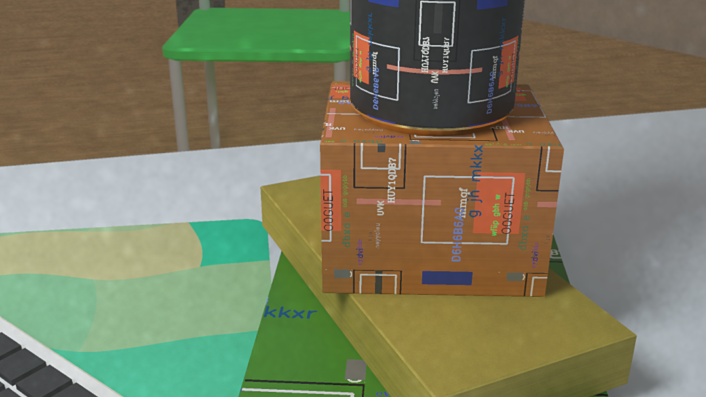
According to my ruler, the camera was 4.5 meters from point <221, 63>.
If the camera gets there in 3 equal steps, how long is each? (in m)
1.5 meters
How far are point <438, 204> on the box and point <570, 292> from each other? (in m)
About 0.107 meters
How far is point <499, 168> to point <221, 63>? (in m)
About 4.21 meters
